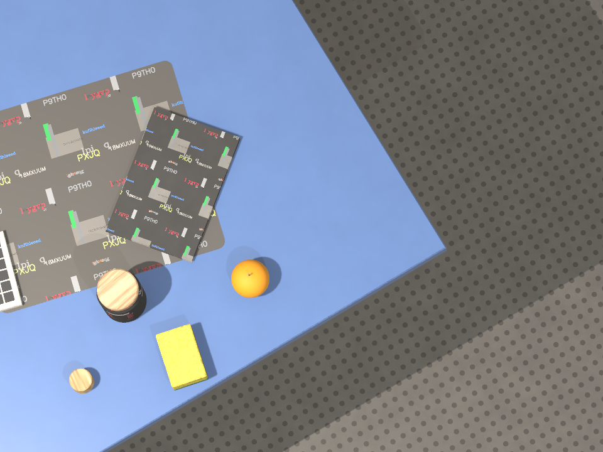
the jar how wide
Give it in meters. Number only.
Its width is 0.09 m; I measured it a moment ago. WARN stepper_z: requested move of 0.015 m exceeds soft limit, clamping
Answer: 0.09
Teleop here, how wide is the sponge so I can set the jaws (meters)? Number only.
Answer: 0.08
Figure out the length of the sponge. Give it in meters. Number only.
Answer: 0.12
